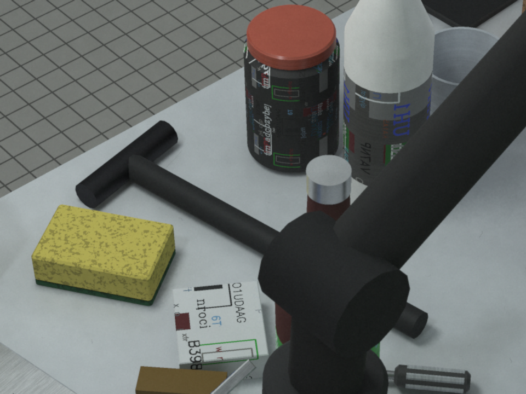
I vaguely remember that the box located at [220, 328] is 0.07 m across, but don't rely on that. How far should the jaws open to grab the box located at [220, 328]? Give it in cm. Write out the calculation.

Distance from the camera ≈ 133.7 cm
Edge pixels: (176, 337), (264, 328)
Span in pixels = √((264 − 176)² + (337 − 328)²) = 88 px
Focal length ≈ 1640 px
True span = distance from the camera × span in pixels ÷ focal length = 133.7 × 88 ÷ 1640 = 7.2 cm
